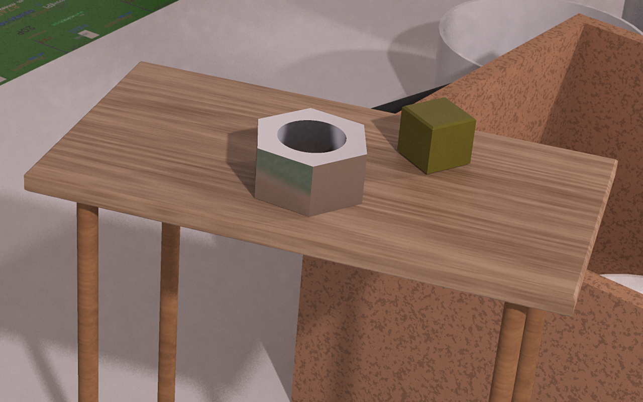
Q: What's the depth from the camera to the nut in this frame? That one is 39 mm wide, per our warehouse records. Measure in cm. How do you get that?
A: Actual size ≈ 3.9 cm (your figure)
Edges: (255, 159), (365, 165)
Apparent size = √((365 - 255)² + (165 - 159)²) = 110 px
Focal length ≈ 1520 px
Depth = focal length · actual size / apparent size = 1520 · 3.9 / 110 = 53.9 cm
